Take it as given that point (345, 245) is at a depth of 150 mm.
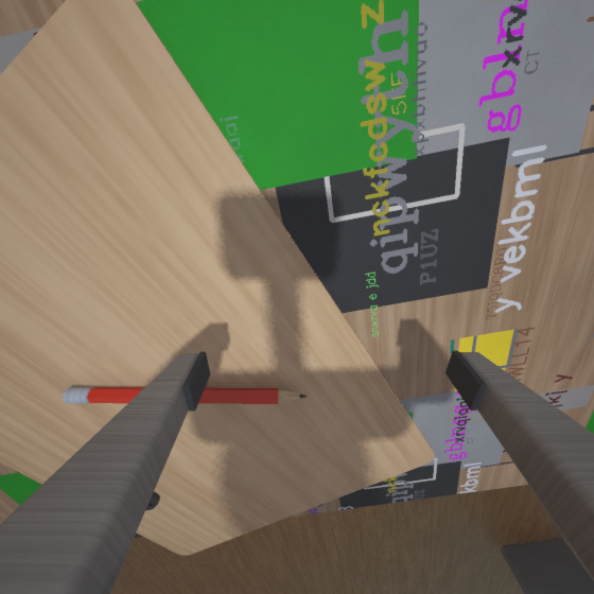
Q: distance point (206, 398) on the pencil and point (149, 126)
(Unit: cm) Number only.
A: 15.8
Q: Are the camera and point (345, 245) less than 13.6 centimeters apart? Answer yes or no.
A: no
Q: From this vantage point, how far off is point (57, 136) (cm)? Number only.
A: 12.1
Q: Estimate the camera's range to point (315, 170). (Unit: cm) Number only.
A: 13.3
